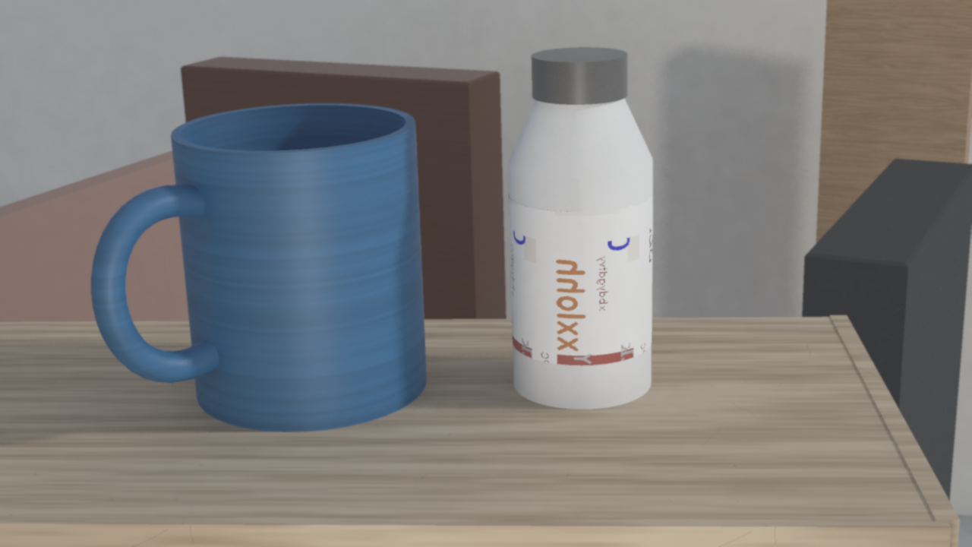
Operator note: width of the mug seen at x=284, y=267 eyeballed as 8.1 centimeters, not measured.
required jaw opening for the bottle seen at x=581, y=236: 4.5 centimeters.
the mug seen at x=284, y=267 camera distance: 41.8 centimeters.
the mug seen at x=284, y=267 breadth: 10.3 centimeters.
